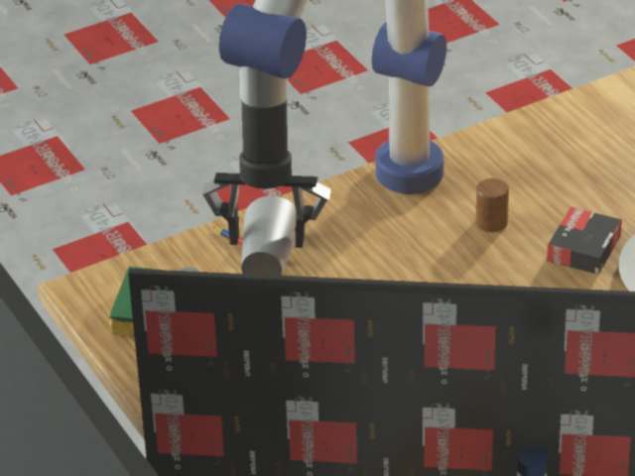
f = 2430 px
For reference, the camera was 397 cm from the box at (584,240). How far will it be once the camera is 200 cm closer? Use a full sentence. That comes to 197 cm.
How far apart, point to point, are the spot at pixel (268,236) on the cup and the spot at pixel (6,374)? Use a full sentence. The segment joining the spot at pixel (268,236) on the cup and the spot at pixel (6,374) has a length of 77 cm.
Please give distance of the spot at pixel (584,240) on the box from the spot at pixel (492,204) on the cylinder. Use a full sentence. As the crow flies, the spot at pixel (584,240) on the box to the spot at pixel (492,204) on the cylinder is 16 cm.
